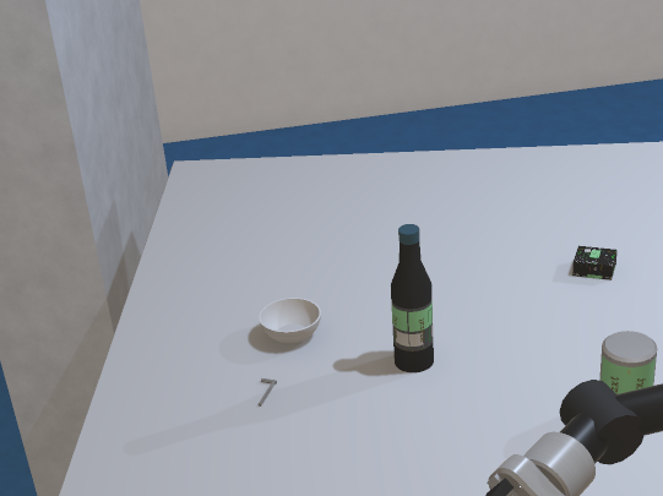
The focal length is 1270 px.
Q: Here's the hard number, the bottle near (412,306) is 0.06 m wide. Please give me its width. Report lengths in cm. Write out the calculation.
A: Physical span = 6.0 cm, as given
No estimate is needed, so the answer is 6.0 cm.
